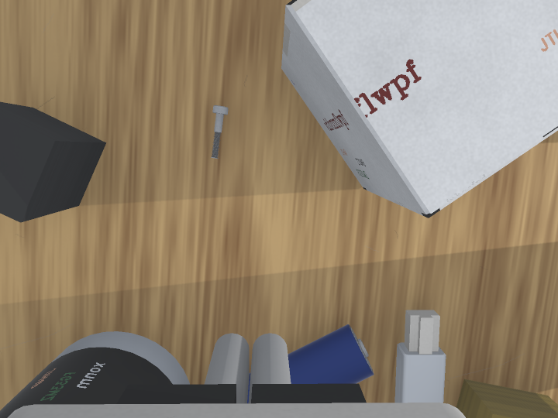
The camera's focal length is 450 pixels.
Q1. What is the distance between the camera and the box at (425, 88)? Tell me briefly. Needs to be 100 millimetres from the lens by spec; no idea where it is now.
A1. Roughly 98 millimetres.

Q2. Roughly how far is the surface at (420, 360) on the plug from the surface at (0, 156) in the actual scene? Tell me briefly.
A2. Just about 162 millimetres.

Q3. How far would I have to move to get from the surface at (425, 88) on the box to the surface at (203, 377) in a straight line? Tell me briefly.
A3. 147 millimetres

